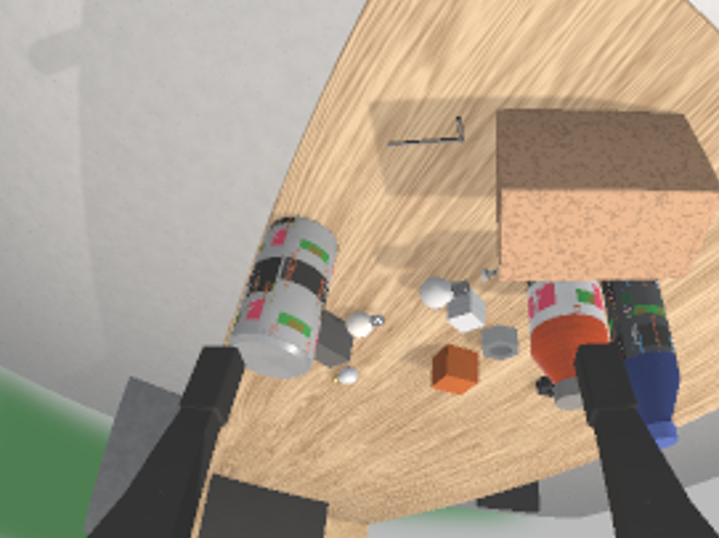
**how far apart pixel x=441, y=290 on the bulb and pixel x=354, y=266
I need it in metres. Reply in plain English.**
Straight line: 0.085m.

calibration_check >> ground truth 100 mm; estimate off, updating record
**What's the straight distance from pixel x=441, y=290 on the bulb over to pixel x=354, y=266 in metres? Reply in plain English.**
It comes to 0.1m.

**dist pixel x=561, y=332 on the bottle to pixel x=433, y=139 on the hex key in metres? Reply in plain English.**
Straight line: 0.192m.

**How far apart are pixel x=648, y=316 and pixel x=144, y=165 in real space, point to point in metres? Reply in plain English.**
I get 1.766m.

